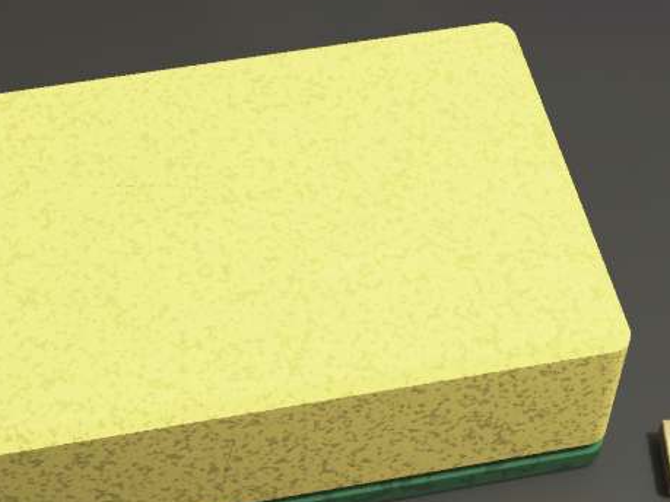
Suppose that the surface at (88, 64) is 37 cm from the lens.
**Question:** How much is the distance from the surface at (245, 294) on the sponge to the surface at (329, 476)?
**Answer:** 3.4 cm

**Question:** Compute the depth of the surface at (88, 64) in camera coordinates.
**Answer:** 37 cm

